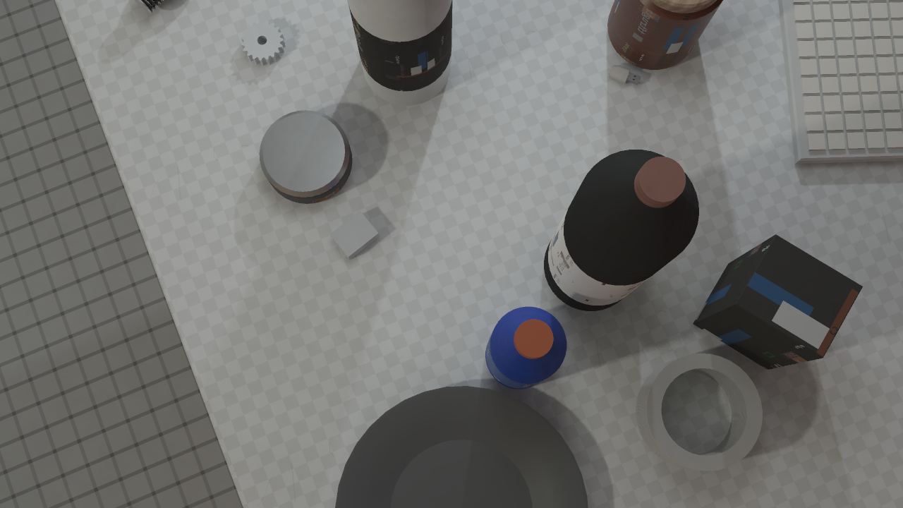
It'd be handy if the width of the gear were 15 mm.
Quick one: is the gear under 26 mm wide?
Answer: No
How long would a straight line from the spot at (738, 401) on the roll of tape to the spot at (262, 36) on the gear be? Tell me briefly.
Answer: It comes to 570 mm.
